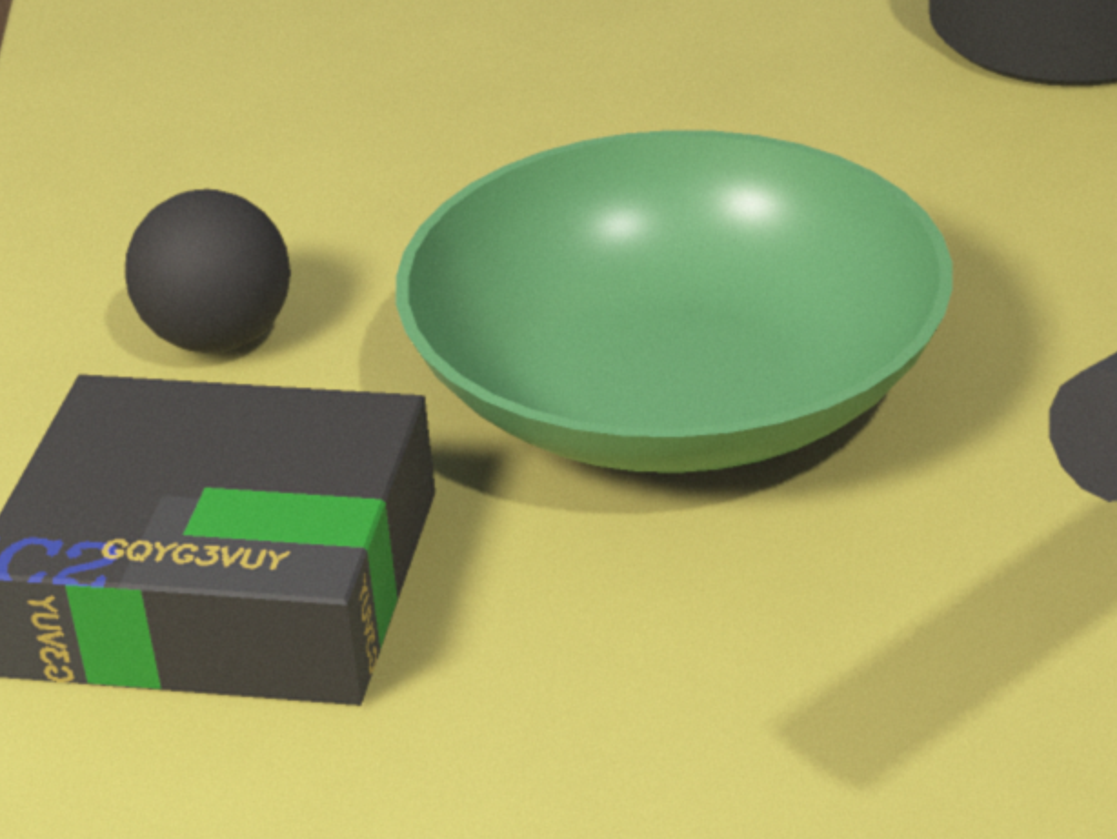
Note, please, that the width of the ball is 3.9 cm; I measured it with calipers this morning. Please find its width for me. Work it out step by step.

True size = 3.9 cm (your figure)
No estimate is needed, so the answer is 3.9 cm.
